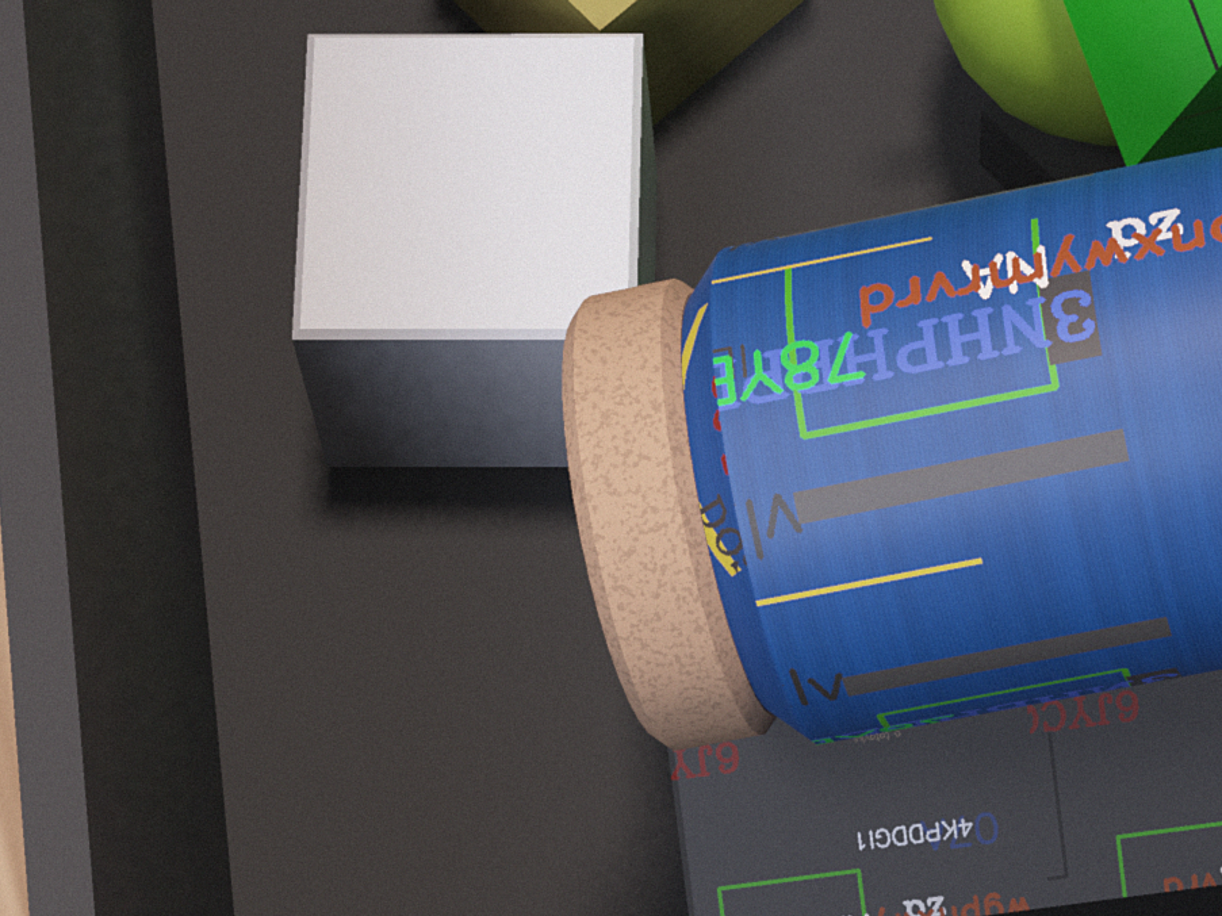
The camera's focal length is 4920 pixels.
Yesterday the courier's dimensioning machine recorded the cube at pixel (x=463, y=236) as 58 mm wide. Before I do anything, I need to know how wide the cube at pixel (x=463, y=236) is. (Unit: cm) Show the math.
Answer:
Physical span: about 5.8 cm, as given
So the width is 5.8 cm.
